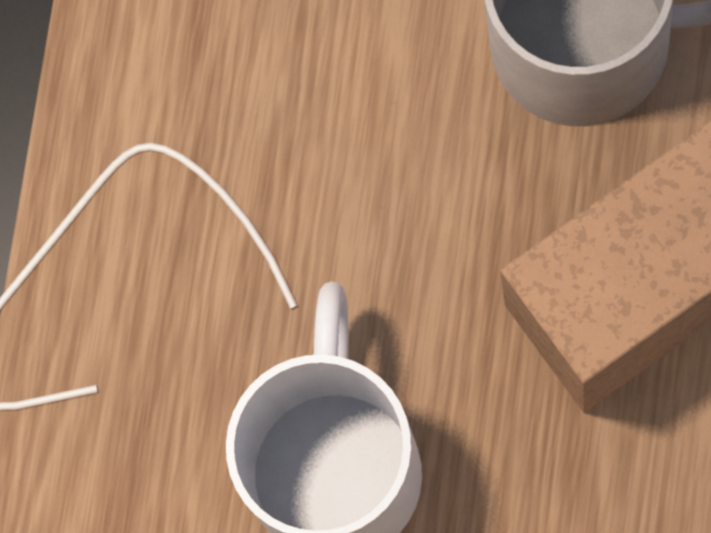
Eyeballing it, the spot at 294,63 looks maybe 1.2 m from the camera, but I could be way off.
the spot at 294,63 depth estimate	1.4 m
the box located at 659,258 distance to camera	1.3 m
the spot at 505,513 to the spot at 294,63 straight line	0.2 m
